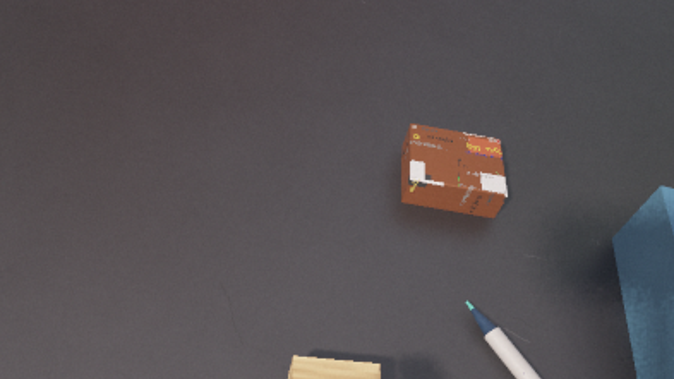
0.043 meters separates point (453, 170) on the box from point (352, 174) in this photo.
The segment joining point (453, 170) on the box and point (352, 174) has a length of 0.043 meters.
